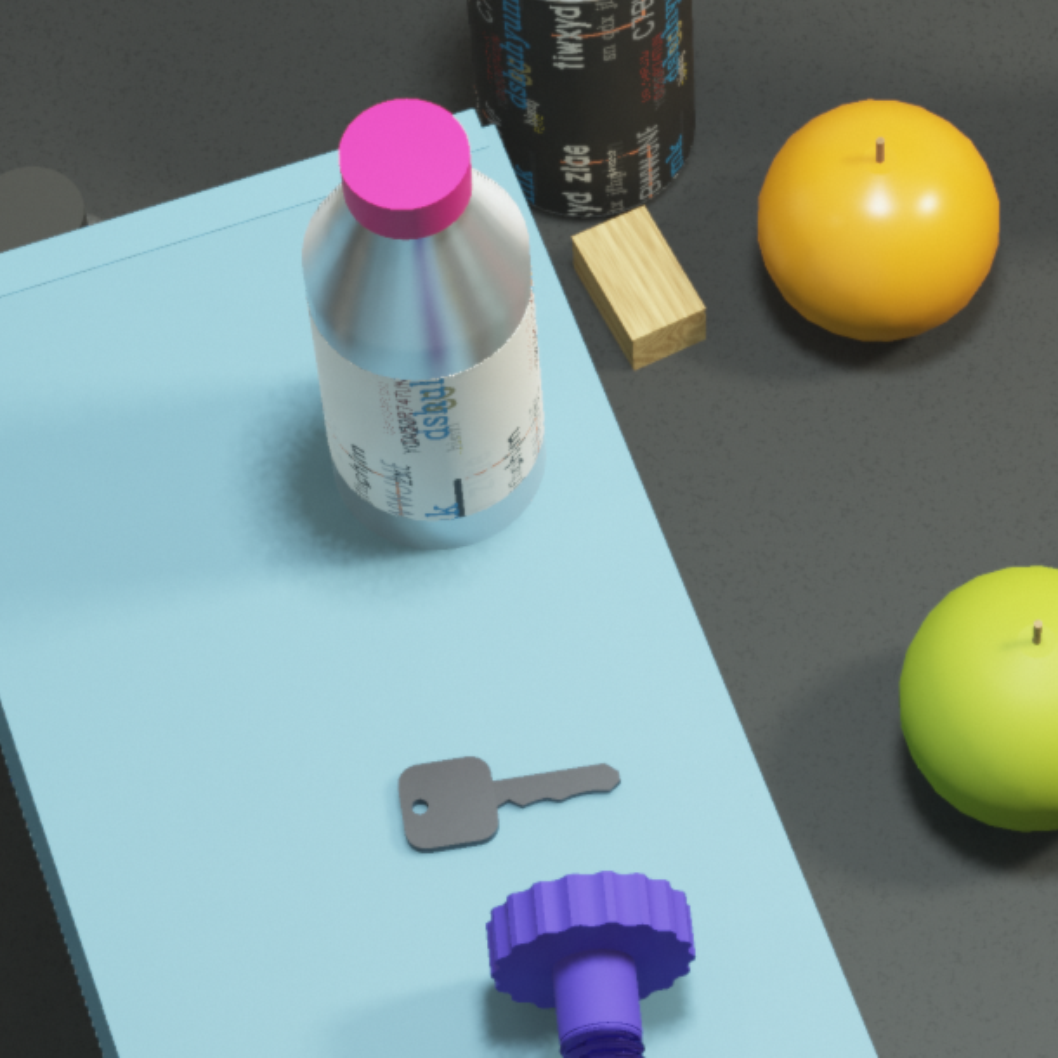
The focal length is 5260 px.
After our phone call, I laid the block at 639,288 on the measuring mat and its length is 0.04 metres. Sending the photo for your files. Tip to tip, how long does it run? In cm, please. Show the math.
True size = 4.0 cm (from the question)
No estimate is needed, so the answer is 4.0 cm.
